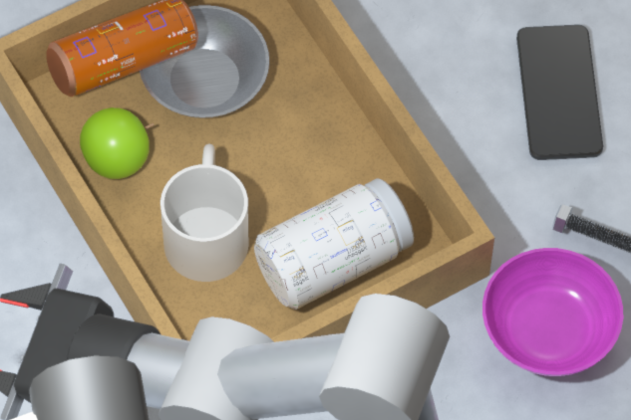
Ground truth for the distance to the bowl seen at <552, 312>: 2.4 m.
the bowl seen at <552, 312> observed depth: 2.4 m
